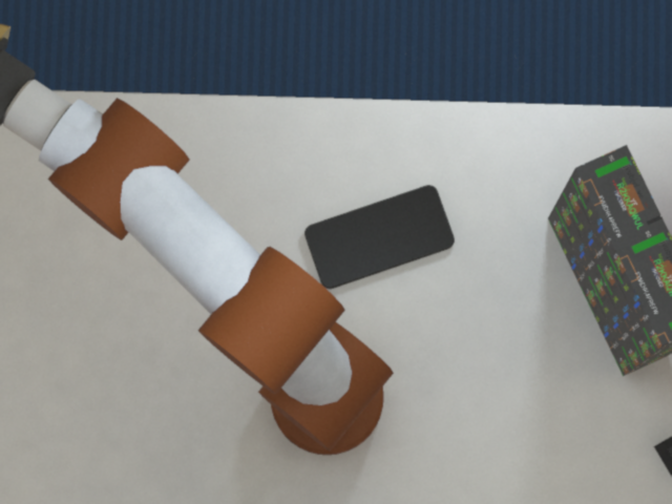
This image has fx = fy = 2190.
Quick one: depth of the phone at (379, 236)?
2.46m
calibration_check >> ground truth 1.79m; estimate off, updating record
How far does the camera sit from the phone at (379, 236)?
1.79m
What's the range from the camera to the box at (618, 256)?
1.57m
